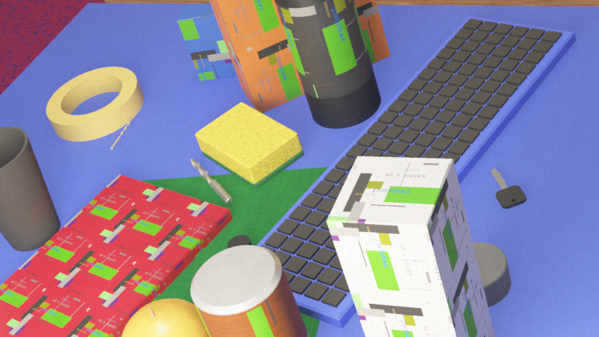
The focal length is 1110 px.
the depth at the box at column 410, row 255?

About 74.6 cm

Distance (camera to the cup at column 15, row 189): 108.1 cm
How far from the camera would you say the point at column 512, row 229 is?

About 97.1 cm

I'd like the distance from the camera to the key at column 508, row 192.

About 100.4 cm

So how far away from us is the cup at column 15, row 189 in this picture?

108.1 cm

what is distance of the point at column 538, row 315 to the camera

About 88.9 cm

